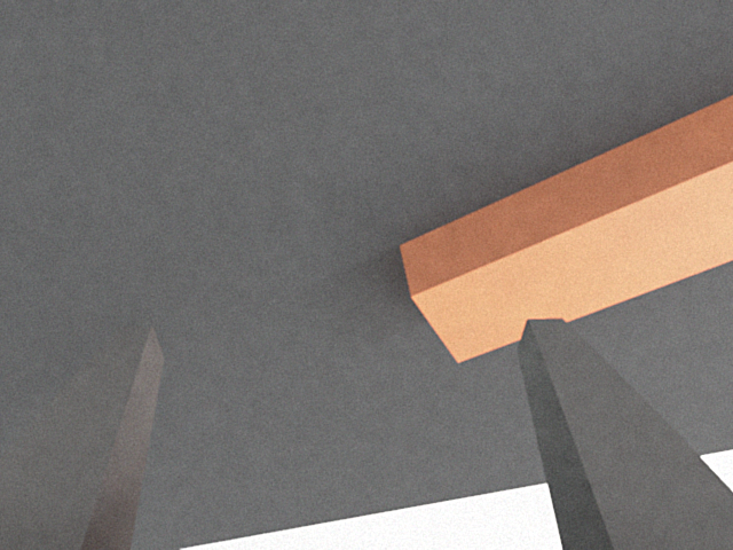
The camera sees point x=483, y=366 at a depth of 21.4cm.
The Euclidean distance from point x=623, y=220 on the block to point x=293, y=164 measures 7.8cm.
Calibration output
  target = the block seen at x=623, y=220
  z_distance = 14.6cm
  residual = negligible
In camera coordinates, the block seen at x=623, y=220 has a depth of 14.6cm.
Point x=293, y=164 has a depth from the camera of 14.7cm.
